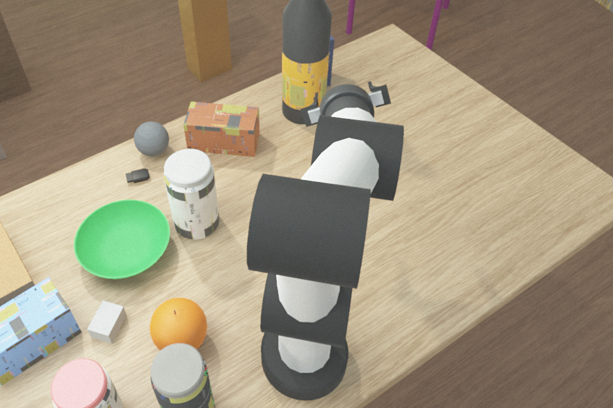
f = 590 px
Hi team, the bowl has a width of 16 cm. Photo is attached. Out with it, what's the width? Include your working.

Actual span = 16.0 cm (your figure)
No estimate is needed, so the answer is 16.0 cm.
